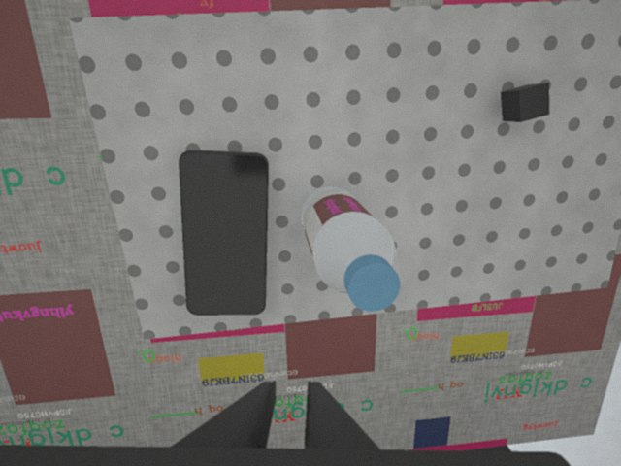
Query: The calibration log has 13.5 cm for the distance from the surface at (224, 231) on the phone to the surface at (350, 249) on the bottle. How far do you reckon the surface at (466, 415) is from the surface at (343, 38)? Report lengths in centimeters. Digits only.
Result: 39.7
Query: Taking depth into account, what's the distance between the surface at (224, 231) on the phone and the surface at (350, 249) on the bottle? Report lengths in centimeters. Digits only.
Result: 13.5
